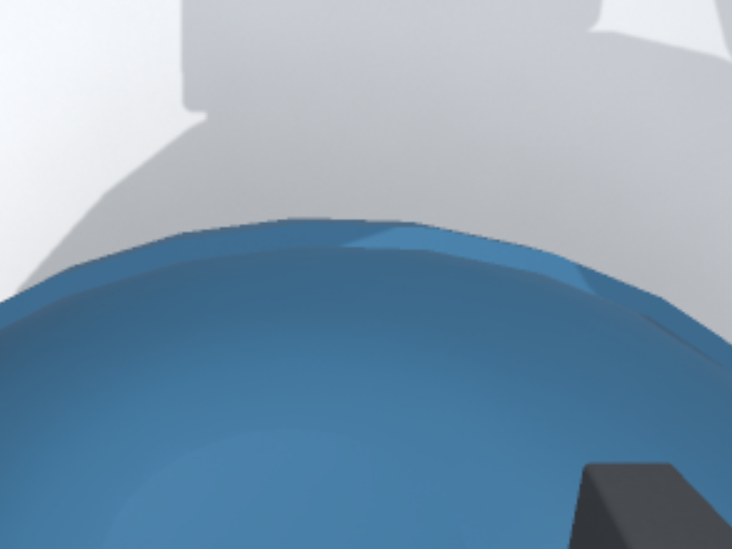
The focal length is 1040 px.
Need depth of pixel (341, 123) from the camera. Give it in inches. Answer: 7.1 in
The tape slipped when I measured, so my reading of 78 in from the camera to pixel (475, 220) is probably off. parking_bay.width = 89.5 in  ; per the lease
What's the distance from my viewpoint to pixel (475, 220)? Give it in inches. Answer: 7.5 in
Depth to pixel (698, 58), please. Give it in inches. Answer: 7.4 in
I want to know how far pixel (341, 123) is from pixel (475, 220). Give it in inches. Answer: 1.2 in
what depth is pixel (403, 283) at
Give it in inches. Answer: 6.7 in
